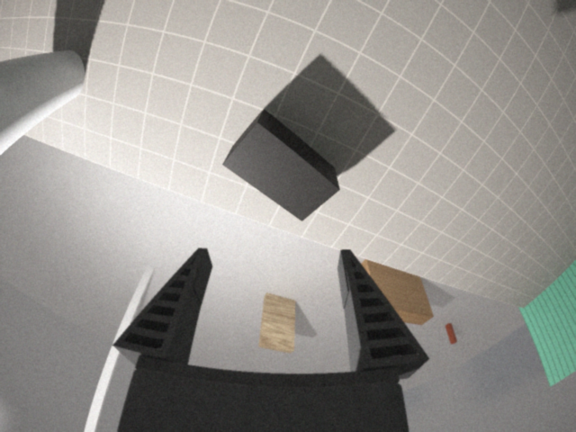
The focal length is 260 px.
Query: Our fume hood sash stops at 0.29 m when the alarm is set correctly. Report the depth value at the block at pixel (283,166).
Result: roughly 0.19 m
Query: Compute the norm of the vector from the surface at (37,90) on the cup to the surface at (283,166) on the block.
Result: roughly 0.21 m
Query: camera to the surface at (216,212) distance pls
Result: roughly 1.42 m
